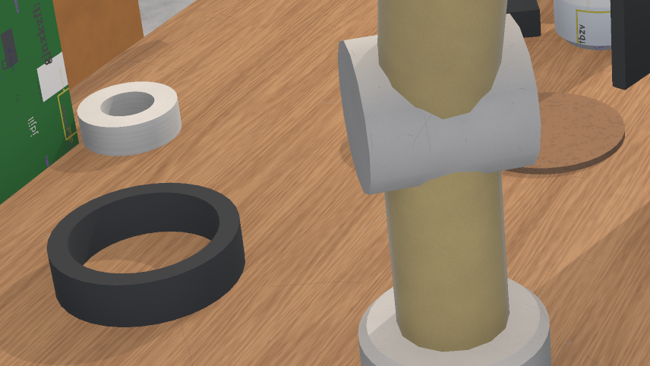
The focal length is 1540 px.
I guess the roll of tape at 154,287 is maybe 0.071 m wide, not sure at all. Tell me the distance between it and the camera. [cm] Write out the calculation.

Physical span ≈ 9.3 cm
Edges: (52, 273), (241, 236)
Span in the image = √((241 - 52)² + (273 - 236)²) = 193 px
Distance = focal length × physical span / span in the image = 1540 × 9.3 / 193 = 74.2 cm
